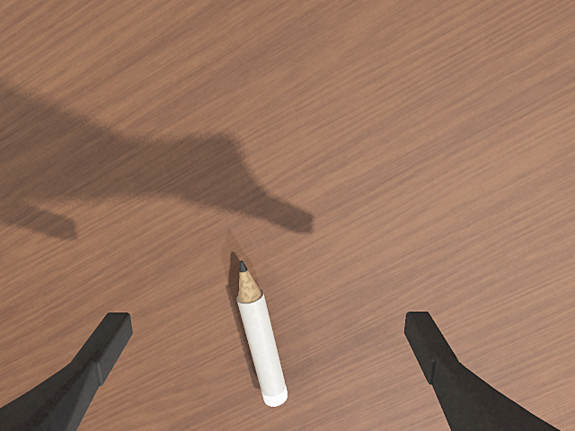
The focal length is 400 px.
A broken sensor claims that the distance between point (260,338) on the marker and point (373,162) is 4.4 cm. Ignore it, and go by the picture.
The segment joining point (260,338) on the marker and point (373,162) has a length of 10.3 cm.
